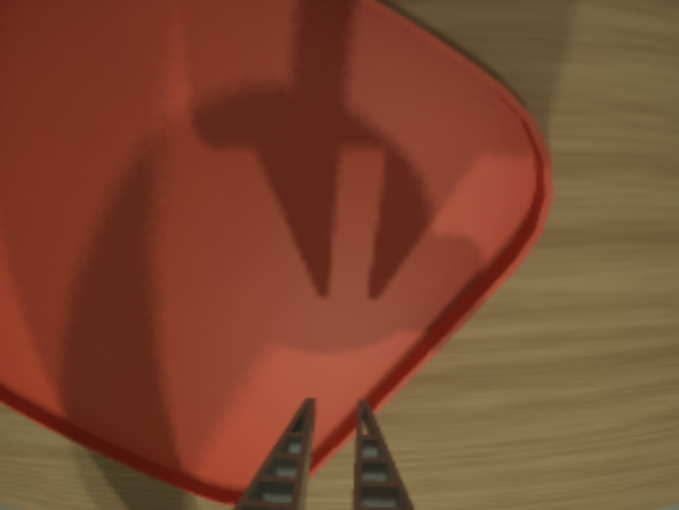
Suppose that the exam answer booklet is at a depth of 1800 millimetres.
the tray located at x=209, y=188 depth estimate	153 millimetres
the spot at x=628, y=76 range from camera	123 millimetres
